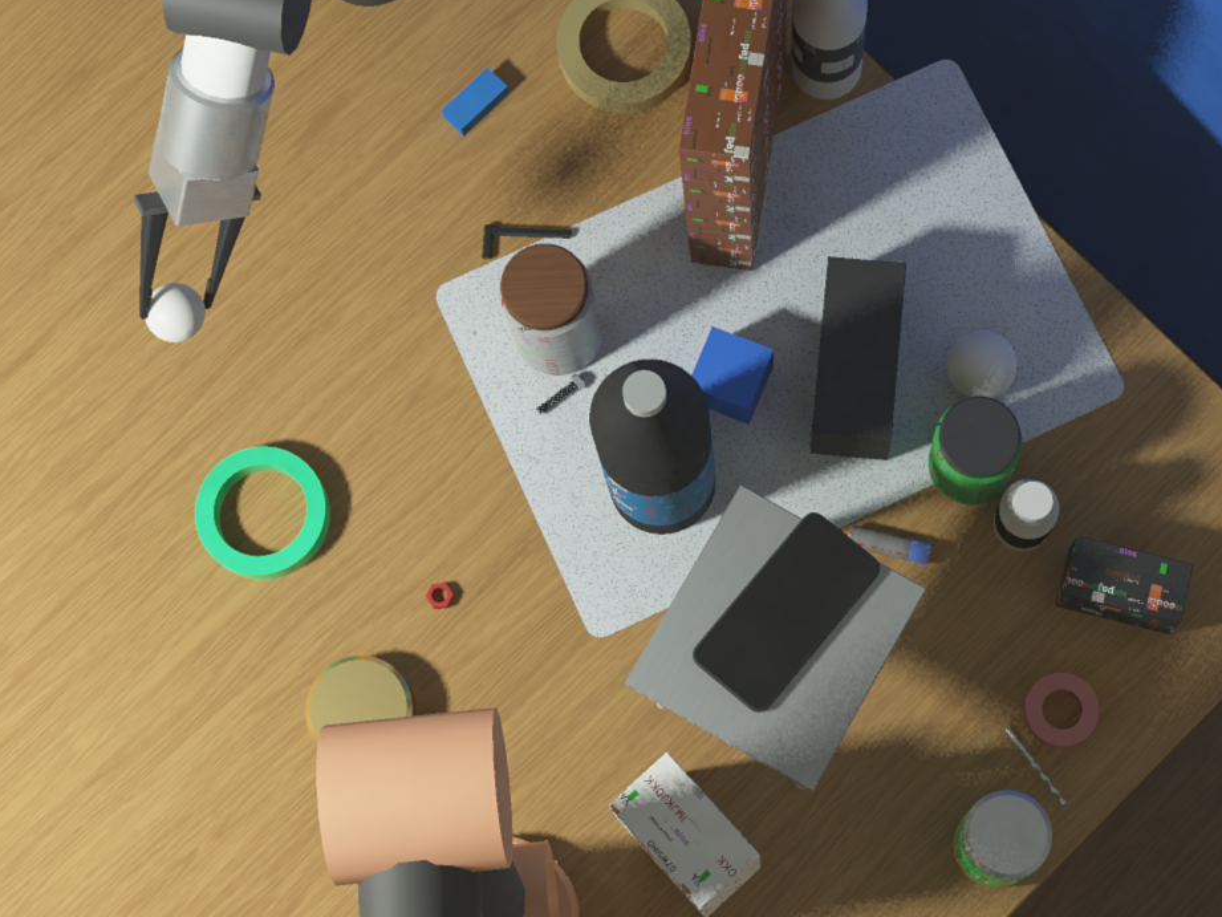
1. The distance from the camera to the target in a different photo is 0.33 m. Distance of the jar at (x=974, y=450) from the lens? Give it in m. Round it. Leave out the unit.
2
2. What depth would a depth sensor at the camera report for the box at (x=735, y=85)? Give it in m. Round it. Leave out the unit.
1.9
